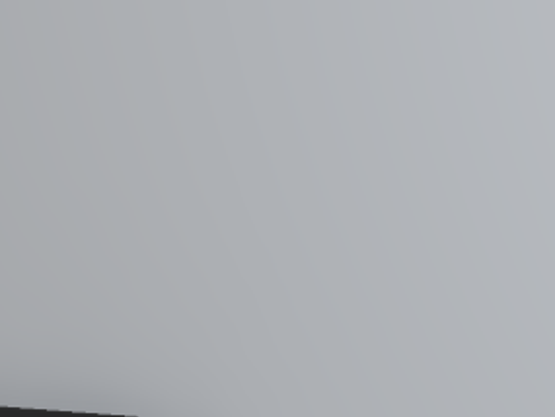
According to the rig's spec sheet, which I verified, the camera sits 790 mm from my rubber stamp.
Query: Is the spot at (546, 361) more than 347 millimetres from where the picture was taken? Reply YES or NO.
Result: NO
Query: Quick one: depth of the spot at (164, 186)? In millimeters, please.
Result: 226
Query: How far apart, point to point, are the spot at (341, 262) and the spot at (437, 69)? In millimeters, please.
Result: 35
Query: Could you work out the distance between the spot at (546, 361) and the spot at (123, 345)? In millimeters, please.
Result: 70
